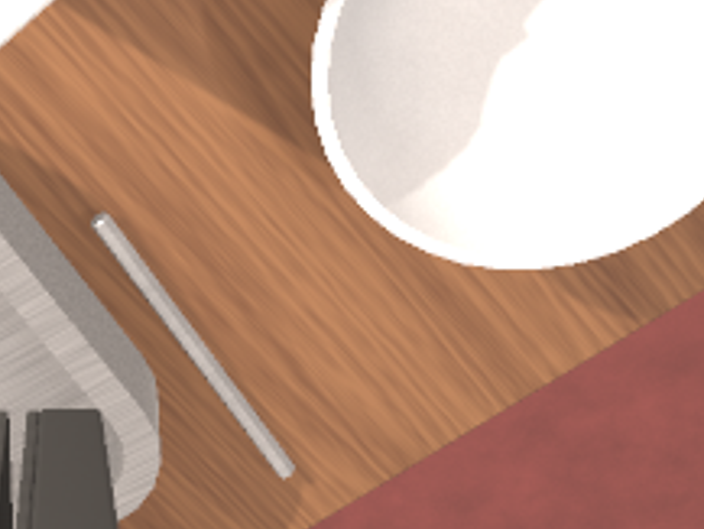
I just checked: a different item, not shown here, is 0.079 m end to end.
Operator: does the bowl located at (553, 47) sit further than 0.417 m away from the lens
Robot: nope
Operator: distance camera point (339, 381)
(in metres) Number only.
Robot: 0.309
